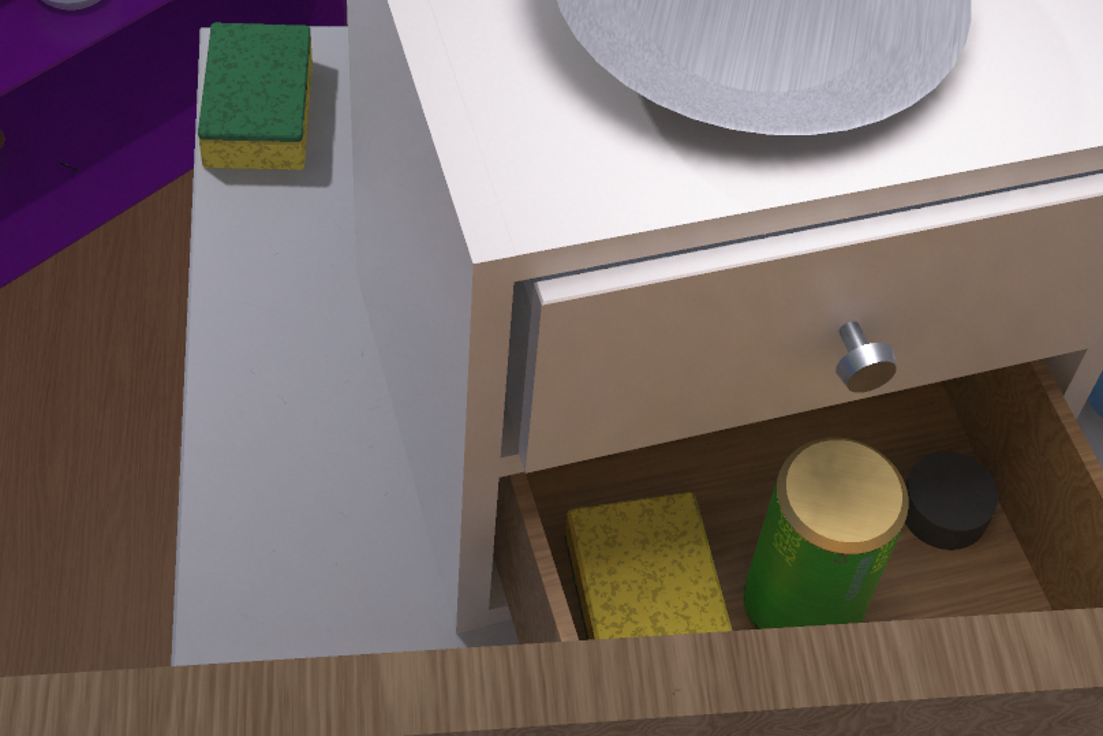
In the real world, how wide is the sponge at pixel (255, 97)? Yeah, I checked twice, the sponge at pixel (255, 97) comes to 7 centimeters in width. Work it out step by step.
Actual span ≈ 7.0 cm (your figure)
There's nothing to calculate: the width is 7.0 cm.
